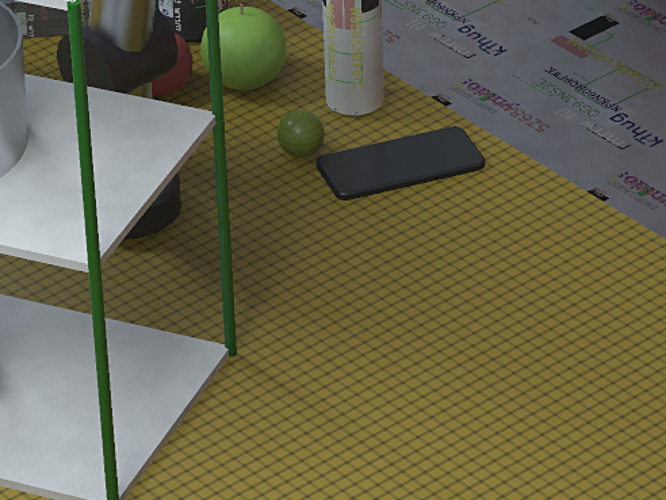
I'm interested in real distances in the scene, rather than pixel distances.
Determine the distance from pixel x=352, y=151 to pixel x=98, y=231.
Around 0.59 m

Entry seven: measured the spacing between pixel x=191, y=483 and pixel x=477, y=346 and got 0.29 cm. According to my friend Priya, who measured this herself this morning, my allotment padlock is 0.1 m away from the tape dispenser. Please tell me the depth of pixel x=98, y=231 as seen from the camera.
Around 2.78 m

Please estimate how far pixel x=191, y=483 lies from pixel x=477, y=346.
It looks closer to 0.29 m, so I'd double-check that 0.29 cm.

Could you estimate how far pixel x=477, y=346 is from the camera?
Around 3.11 m

